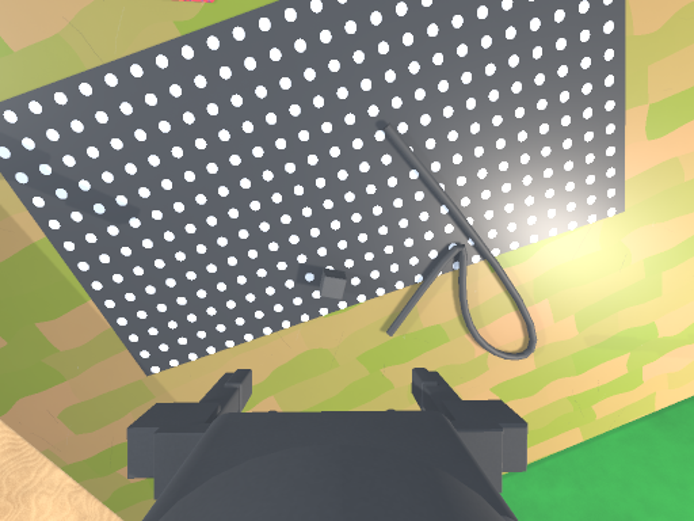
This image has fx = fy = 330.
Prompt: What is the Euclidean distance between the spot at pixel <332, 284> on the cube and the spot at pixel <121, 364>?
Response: 20.5 centimeters

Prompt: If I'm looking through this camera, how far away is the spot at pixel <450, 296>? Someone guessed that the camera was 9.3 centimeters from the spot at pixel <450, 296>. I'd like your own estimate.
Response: 30.9 centimeters

